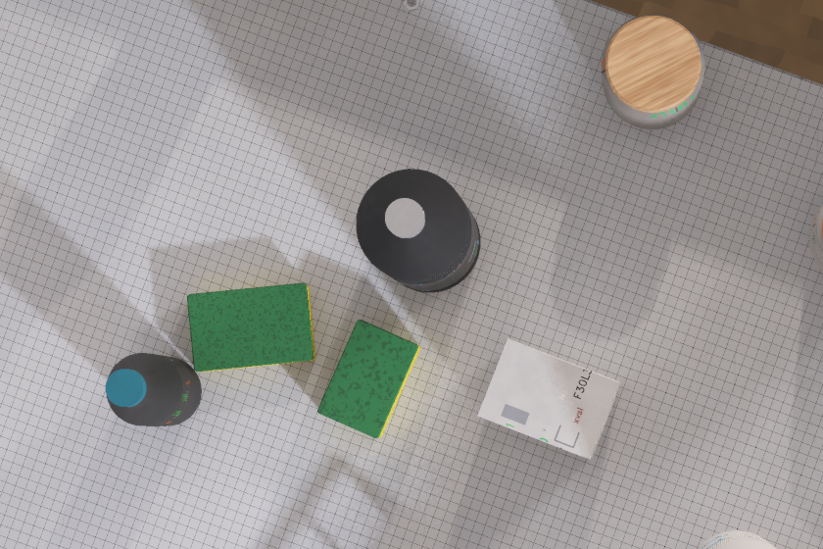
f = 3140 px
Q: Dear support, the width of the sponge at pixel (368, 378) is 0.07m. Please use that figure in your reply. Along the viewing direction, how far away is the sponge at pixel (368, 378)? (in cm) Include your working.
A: Real size = 7.0 cm (from the question)
Endpoints: (337, 365), (400, 393)
Size in pixels = sqrt((400 - 337)^2 + (393 - 365)^2) = 69 px
Depth = focal length * real size / size in pixels = 3140 * 7.0 / 69 = 318.6 cm
